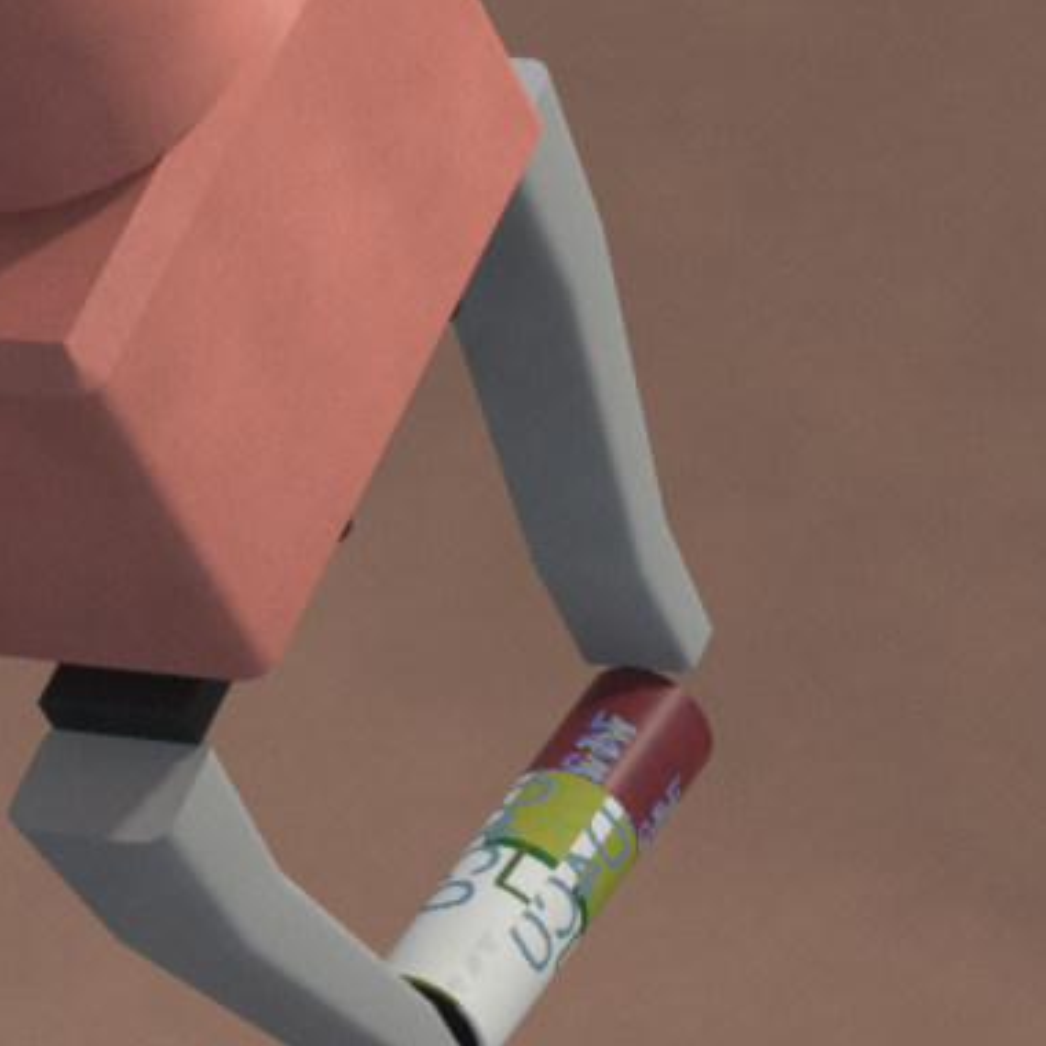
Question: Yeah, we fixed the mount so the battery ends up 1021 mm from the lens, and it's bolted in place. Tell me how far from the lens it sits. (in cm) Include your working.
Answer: Distance from the camera = 102.1 cm (given)
So the depth is 102.1 cm.
